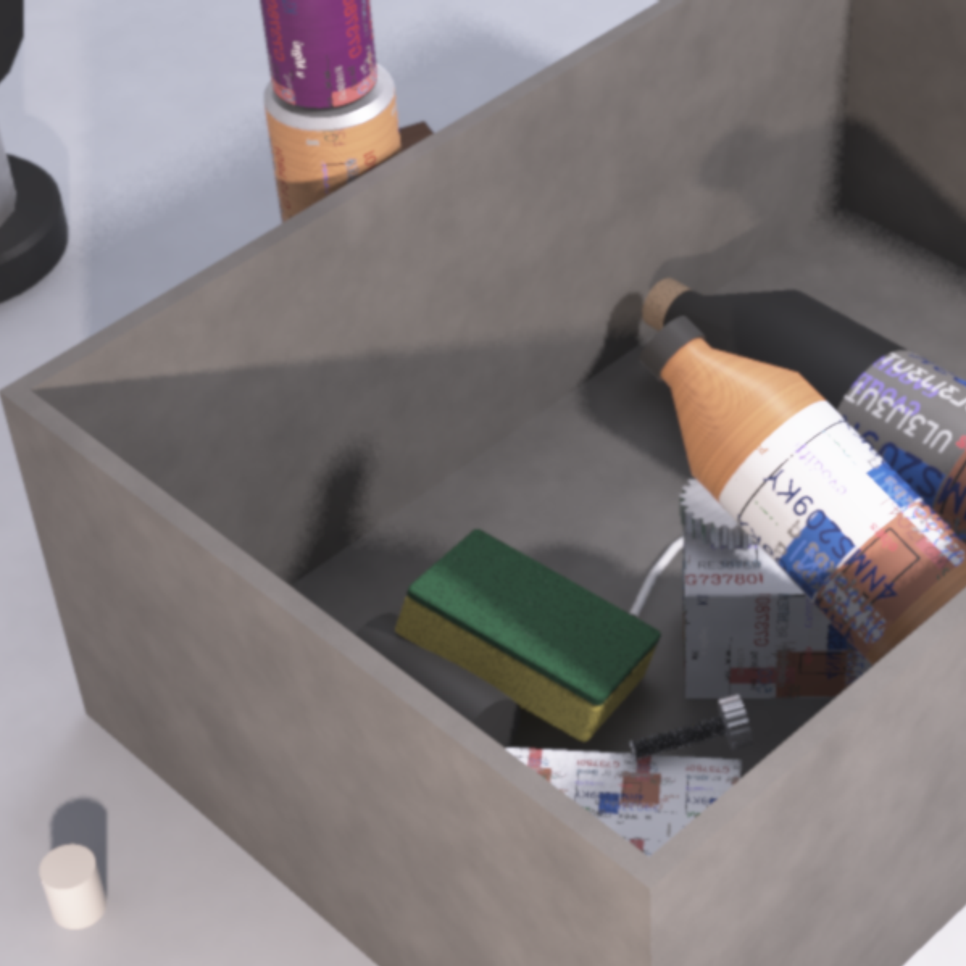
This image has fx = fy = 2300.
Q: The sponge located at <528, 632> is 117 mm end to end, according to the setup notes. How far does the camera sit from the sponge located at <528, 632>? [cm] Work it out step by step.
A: Physical size ≈ 11.7 cm (as stated)
Opposite edges: (426, 572), (630, 691)
Apparent size = √((630 − 426)² + (691 − 572)²) = 236 px
Distance from the camera = focal length × physical size ÷ apparent size = 2300 × 11.7 ÷ 236 = 114.0 cm
